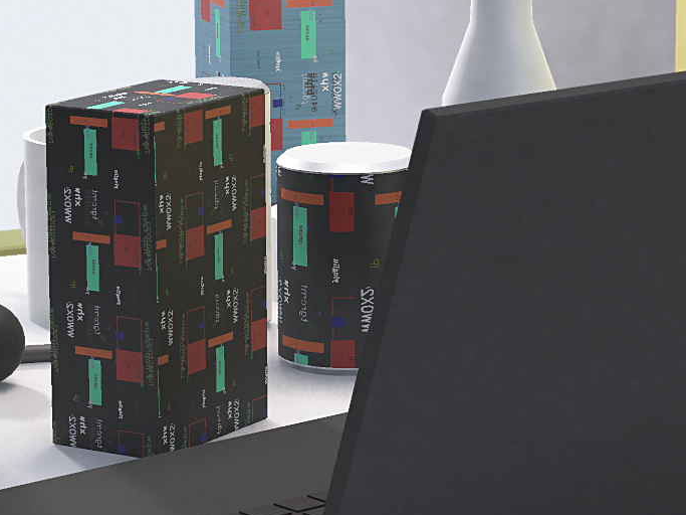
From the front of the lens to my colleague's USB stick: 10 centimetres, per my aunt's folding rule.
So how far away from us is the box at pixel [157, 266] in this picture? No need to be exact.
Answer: 149 centimetres
